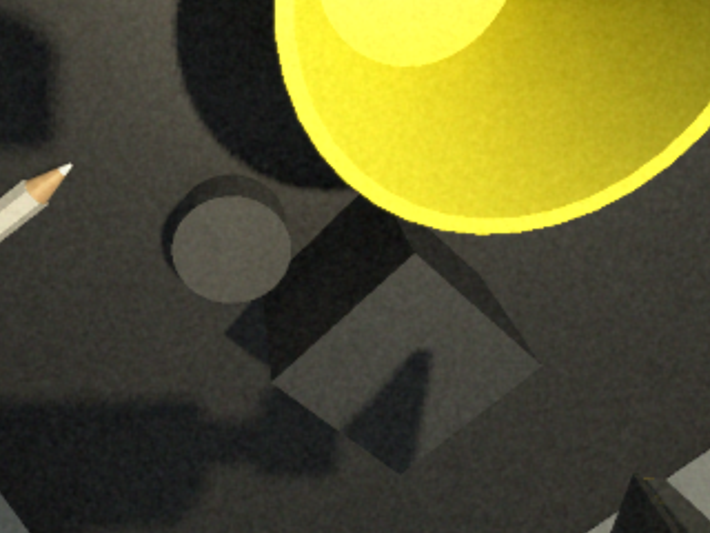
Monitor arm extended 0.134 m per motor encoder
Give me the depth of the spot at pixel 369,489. Around 0.267 m.
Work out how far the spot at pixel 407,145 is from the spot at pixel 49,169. Around 0.105 m.
